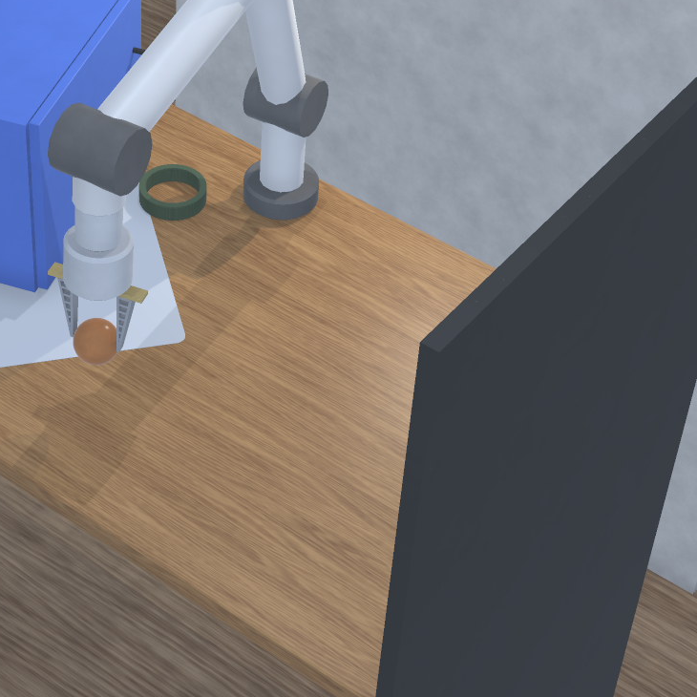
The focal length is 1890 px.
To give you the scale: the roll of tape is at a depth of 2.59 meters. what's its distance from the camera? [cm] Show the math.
Depth = 259.0 cm (your figure)
No estimate is needed, so the answer is 259.0 cm.
